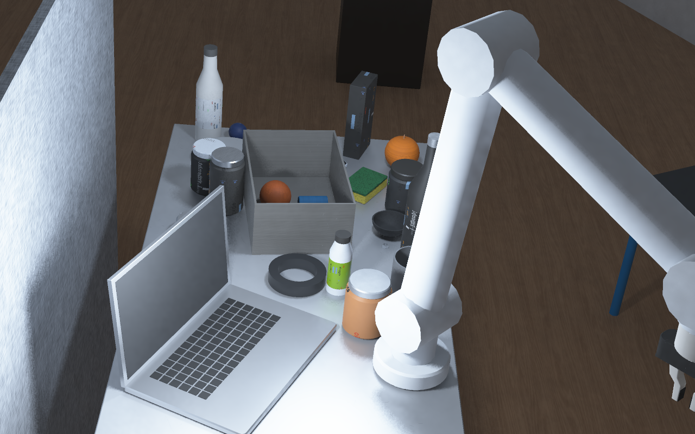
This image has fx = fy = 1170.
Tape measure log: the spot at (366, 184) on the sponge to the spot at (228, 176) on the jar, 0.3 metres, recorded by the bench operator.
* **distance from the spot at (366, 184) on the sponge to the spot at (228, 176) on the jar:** 0.3 metres.
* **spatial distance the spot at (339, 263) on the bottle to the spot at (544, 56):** 2.8 metres.
